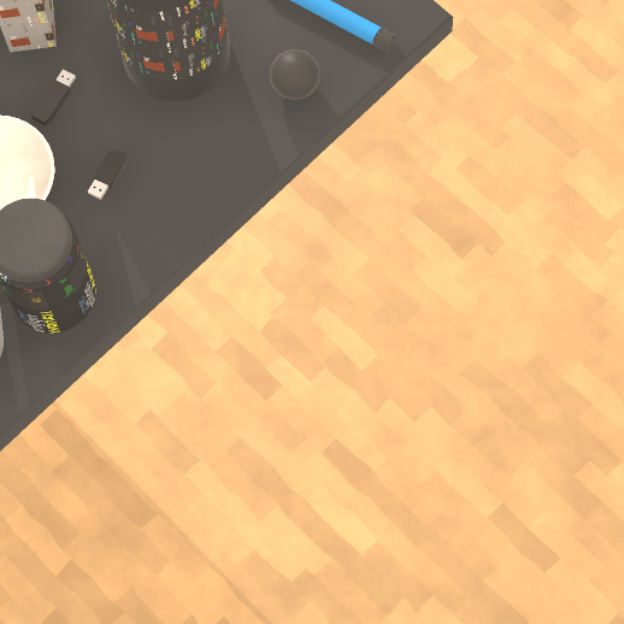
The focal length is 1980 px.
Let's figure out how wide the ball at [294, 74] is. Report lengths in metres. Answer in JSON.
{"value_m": 0.04}
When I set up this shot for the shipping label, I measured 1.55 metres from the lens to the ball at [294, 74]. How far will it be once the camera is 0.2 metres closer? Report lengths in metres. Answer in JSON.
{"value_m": 1.35}
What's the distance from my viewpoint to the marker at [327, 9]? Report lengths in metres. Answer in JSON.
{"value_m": 1.6}
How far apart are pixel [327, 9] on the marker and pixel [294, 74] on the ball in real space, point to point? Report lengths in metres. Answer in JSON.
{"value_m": 0.08}
